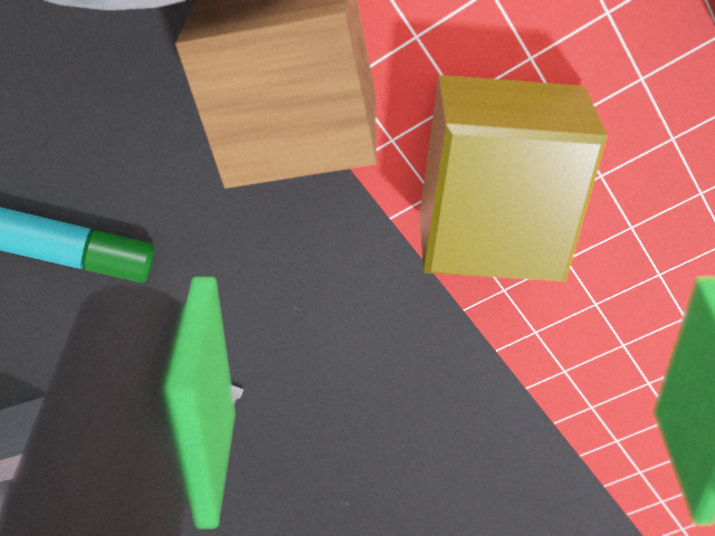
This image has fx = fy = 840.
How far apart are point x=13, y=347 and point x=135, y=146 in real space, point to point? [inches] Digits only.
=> 2.9
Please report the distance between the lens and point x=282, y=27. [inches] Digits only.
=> 5.3
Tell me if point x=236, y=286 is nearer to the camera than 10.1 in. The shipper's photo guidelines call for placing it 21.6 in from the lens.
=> Yep.
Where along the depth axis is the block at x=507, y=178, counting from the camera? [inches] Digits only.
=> 6.2
